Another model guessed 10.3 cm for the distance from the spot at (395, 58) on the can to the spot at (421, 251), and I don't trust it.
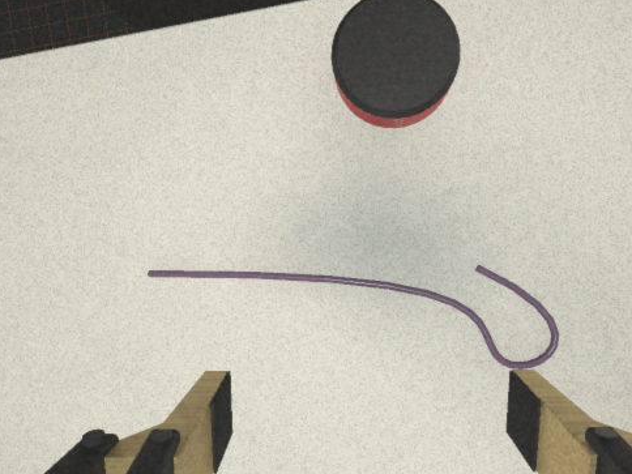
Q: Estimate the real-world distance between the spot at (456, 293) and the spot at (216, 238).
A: 18.4 cm
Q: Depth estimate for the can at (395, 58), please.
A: 29 cm
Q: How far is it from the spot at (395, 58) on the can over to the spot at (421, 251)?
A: 13.4 cm
